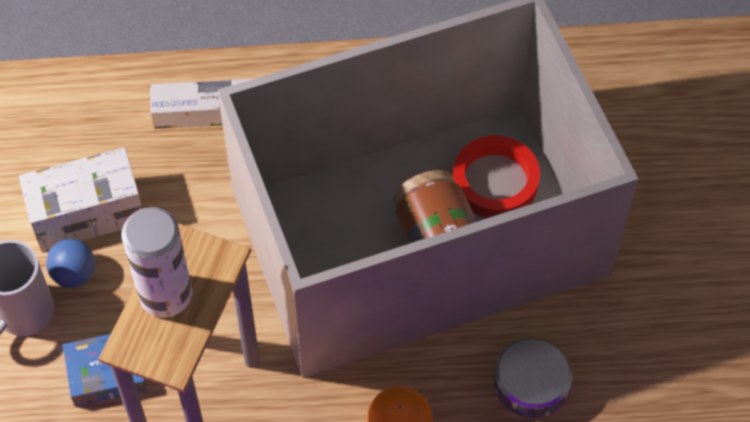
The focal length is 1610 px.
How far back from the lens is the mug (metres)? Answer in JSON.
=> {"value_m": 1.79}
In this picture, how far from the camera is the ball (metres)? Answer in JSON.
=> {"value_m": 1.84}
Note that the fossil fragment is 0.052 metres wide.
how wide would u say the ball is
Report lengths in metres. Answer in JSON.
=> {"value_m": 0.05}
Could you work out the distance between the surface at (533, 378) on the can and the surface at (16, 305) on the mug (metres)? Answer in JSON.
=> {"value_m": 0.58}
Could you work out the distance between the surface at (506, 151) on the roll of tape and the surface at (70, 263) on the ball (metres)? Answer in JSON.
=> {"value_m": 0.54}
